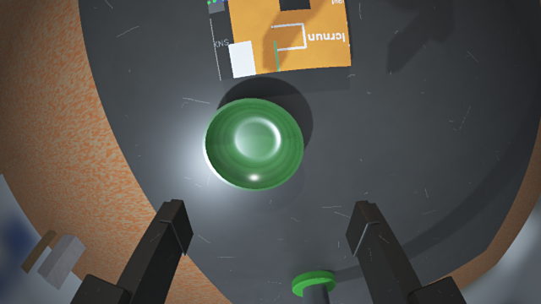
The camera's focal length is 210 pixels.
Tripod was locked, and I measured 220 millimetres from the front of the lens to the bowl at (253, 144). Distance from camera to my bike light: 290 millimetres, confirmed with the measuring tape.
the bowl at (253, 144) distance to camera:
220 millimetres
